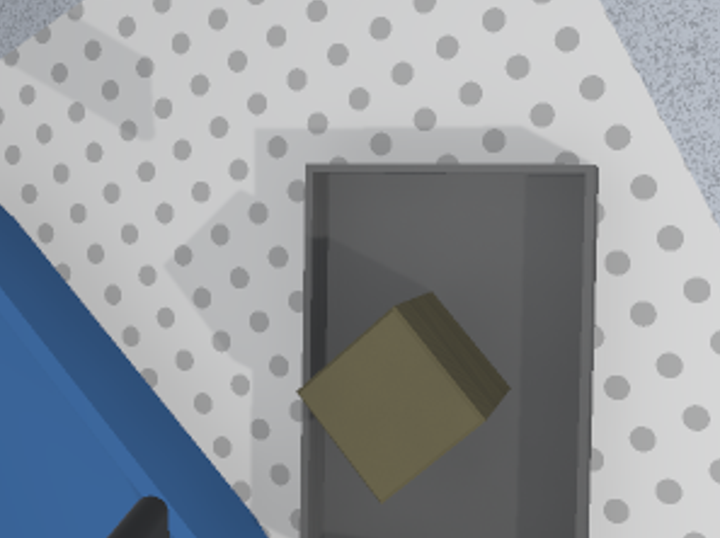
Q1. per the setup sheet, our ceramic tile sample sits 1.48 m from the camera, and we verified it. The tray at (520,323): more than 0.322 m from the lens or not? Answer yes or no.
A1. no

